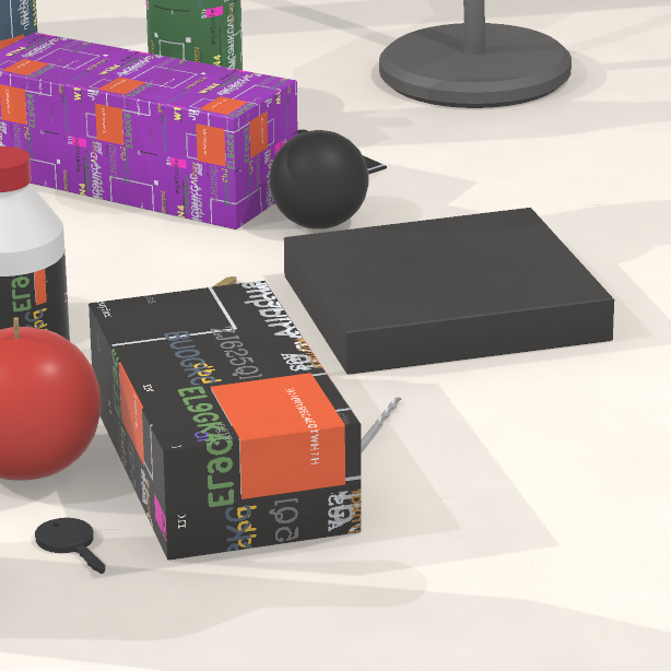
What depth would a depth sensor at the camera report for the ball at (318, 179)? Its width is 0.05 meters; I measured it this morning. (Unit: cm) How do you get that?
True size = 5.0 cm (from the question)
Edges: (284, 214), (353, 144)
Size in pixels = √((353 − 284)² + (214 − 144)²) = 98 px
Focal length ≈ 2570 px
Distance from the camera = focal length × true size / size in pixels = 2570 × 5.0 / 98 = 131.1 cm
